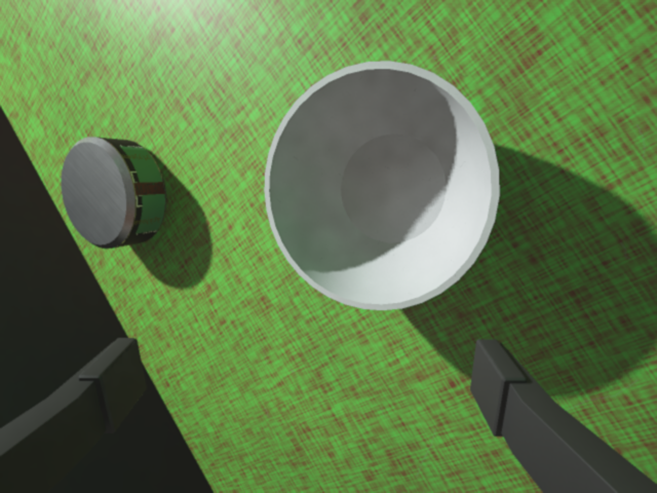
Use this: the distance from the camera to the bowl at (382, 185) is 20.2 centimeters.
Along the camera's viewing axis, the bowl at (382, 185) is 20.2 centimeters out.
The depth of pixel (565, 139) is 16.6 centimeters.
